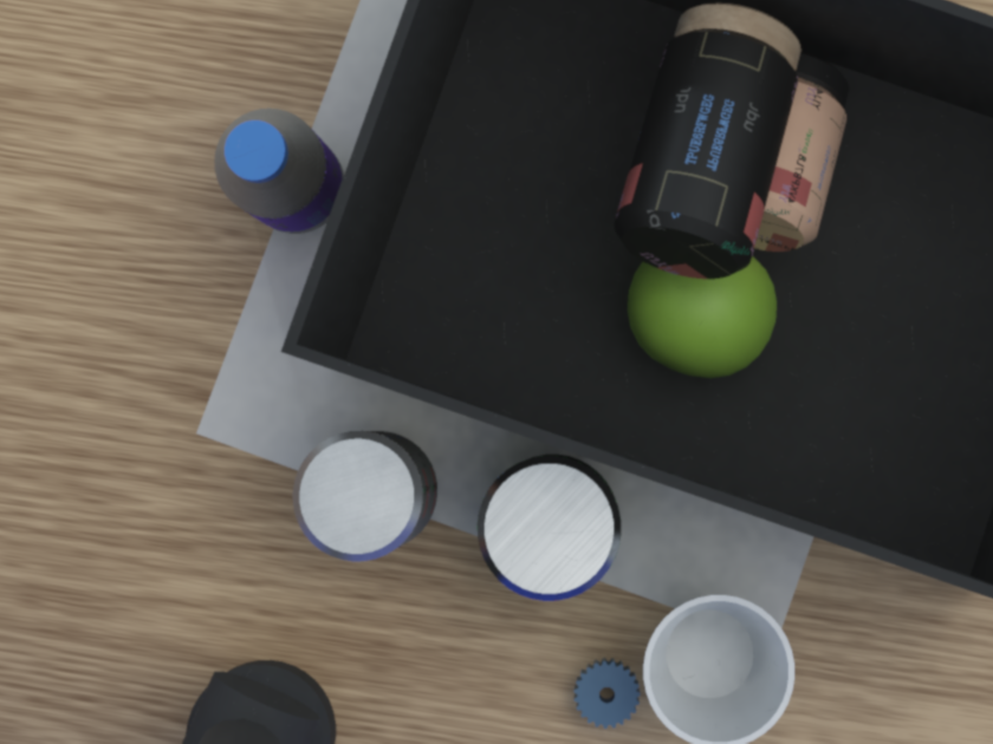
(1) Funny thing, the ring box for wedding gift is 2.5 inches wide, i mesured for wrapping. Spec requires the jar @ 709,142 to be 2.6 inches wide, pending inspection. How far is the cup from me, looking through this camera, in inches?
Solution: roughly 50 inches
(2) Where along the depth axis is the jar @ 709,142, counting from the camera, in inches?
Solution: roughly 44.7 inches
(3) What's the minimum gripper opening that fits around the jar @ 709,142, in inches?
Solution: roughly 2.7 inches
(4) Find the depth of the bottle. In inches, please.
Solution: roughly 45 inches
